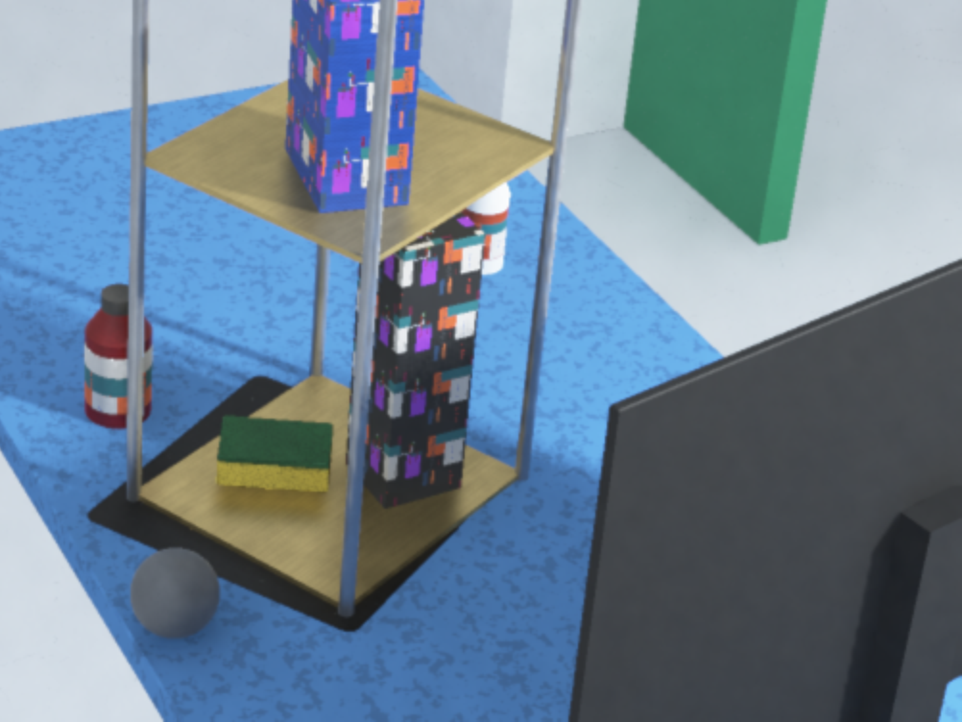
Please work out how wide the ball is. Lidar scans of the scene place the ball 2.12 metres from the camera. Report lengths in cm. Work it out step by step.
Depth ≈ 212.0 cm (given)
Opposite edges: (131, 593), (219, 593)
Apparent span = 219 - 131 = 88 px
Focal length ≈ 2560 px
Real span = depth * apparent span / focal length = 212.0 * 88 / 2560 = 7.3 cm
